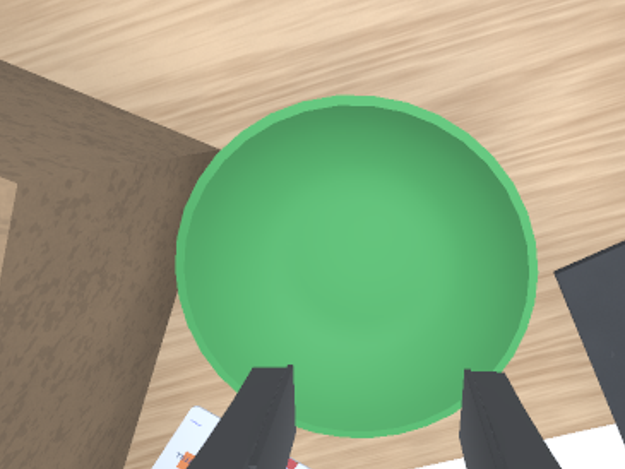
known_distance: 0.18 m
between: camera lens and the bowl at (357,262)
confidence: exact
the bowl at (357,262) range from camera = 0.18 m.
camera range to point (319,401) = 0.18 m.
